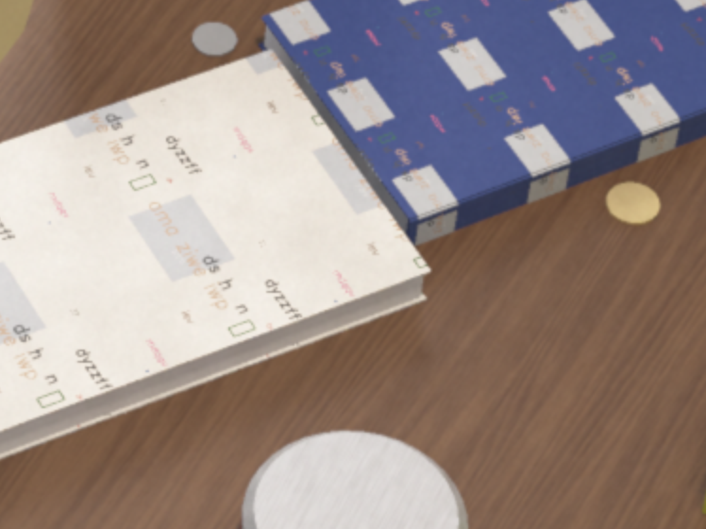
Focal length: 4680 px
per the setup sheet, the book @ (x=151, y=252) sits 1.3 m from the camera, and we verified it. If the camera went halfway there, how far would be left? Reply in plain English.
That would be 0.65 m.
